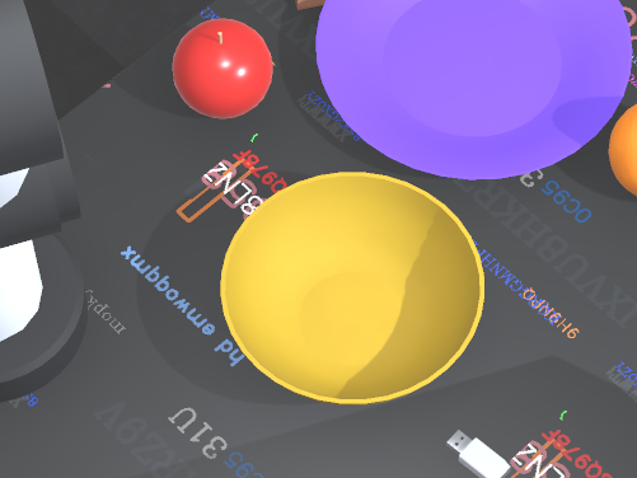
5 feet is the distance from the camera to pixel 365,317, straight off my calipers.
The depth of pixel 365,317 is 5 feet.
